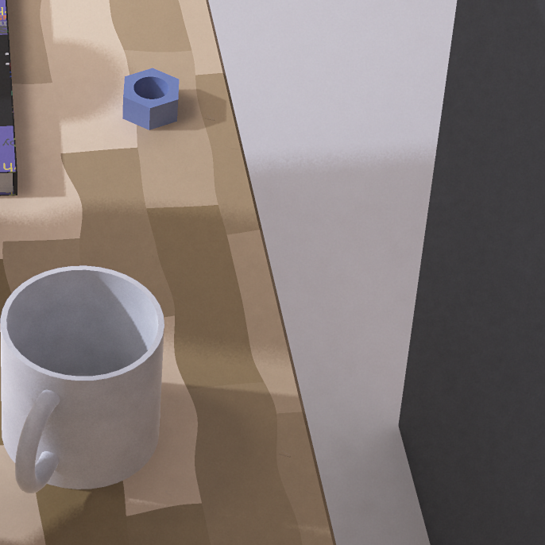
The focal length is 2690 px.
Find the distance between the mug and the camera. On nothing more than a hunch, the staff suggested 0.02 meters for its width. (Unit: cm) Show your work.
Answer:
Physical size ≈ 8.0 cm
Edge pixels: (1, 379), (161, 379)
Size in the image = 161 − 1 = 160 px
Distance from the camera = focal length × physical size ÷ size in the image = 2690 × 8.0 ÷ 160 = 134.5 cm
